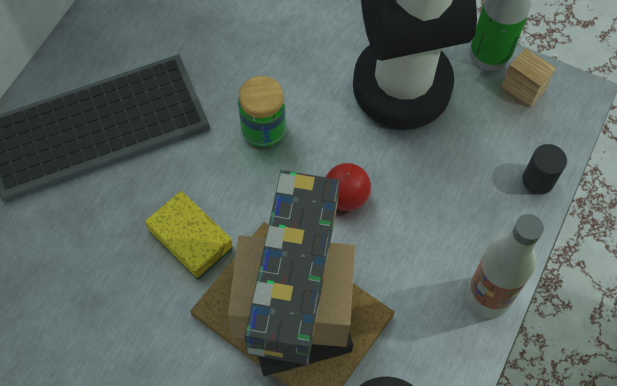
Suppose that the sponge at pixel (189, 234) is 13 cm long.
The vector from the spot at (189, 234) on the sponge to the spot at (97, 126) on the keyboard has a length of 28 cm.
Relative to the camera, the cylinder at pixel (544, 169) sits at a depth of 145 cm.
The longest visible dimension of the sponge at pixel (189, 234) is 13 cm.
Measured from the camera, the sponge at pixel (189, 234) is 144 cm away.
